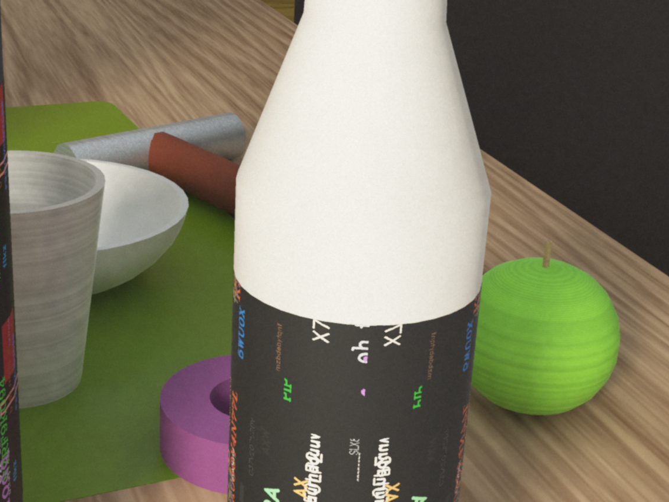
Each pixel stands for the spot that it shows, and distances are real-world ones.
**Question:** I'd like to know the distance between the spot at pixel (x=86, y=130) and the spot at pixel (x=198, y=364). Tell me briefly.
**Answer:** That's roughly 0.35 m.

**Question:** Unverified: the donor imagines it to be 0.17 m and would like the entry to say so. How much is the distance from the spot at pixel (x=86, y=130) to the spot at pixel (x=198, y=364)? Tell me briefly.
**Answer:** roughly 0.35 m

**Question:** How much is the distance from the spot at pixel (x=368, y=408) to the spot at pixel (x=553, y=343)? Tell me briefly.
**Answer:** 0.18 m

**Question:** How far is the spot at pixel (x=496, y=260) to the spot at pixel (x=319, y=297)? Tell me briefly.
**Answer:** ~0.35 m

